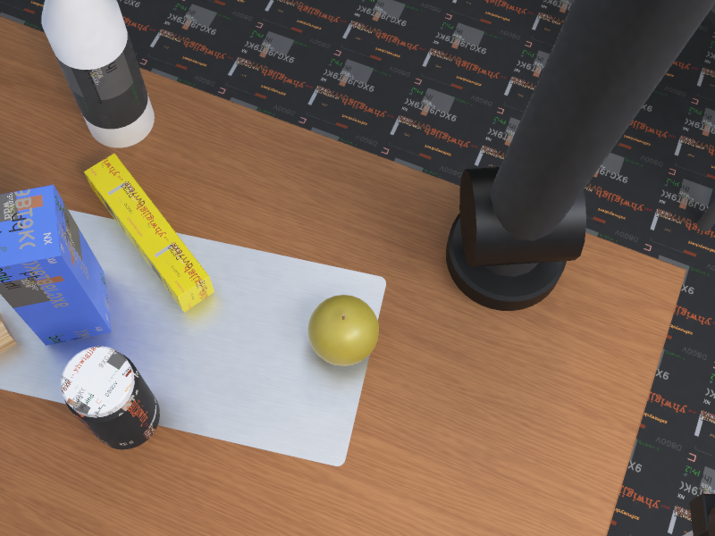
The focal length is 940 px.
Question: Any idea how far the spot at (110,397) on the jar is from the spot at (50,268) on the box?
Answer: approx. 4.9 inches

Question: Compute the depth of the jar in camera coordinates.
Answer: approx. 32.2 inches

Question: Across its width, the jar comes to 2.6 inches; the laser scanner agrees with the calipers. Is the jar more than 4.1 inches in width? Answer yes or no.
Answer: no

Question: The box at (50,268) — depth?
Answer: approx. 32.7 inches

